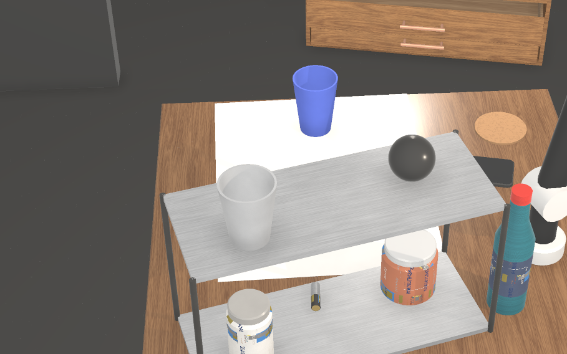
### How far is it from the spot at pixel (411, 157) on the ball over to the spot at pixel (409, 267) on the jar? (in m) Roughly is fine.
Approx. 0.2 m.

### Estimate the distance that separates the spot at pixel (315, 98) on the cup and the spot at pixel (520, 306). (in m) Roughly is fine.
Approx. 0.5 m.

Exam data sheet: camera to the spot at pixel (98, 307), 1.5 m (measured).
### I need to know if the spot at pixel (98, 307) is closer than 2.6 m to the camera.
Yes.

